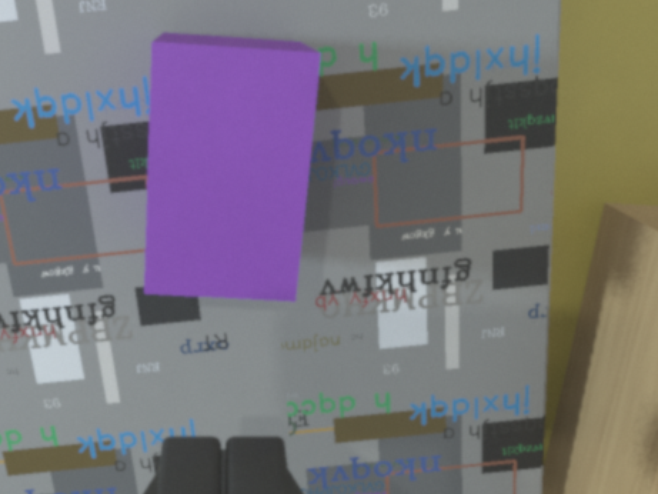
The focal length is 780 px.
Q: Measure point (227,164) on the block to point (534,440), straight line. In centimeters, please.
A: 12.1 cm.
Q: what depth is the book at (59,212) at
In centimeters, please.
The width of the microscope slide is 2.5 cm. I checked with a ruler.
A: 17.7 cm.
